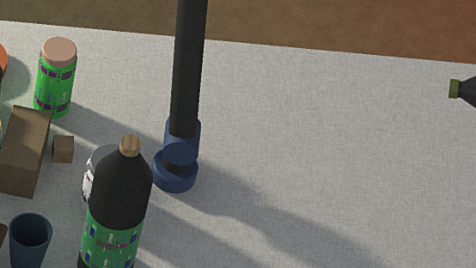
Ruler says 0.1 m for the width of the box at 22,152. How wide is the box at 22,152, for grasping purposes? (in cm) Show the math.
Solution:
True span ≈ 10.0 cm (as stated)
No estimate is needed, so the answer is 10.0 cm.
